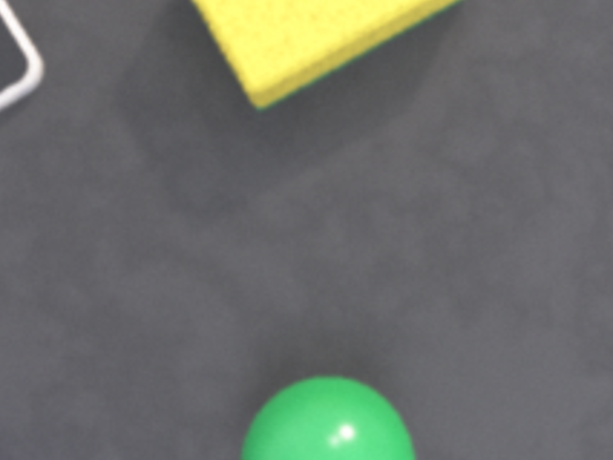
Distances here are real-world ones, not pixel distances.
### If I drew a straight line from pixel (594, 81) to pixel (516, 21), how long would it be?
about 3.8 centimeters

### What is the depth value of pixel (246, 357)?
about 28.5 centimeters

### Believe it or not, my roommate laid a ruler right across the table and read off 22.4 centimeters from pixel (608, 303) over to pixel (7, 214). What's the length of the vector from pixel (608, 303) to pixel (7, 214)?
22.4 centimeters

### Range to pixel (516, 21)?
about 29.1 centimeters

